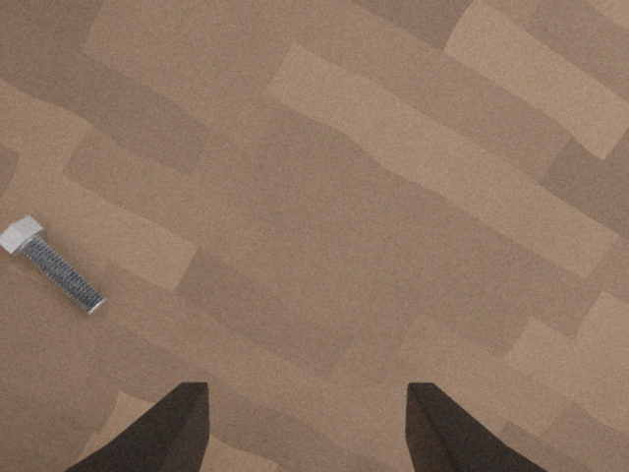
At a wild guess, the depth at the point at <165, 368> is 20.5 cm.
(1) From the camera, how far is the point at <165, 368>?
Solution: 17.4 cm
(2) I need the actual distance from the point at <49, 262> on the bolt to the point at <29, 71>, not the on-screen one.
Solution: 6.4 cm
